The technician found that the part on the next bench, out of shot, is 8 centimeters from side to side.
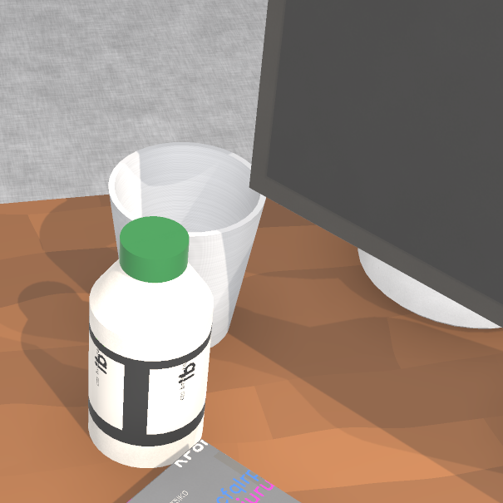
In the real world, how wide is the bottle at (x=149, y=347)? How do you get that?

Distance from the camera ~ 62.0 cm
Edges: (89, 341), (210, 342)
Size in the image = sqrt((210 - 89)**2 + (342 - 341)**2) = 121 px
Focal length ~ 1390 px
Actual size = distance from the camera * size in the image / focal length = 62.0 * 121 / 1390 = 5.4 cm
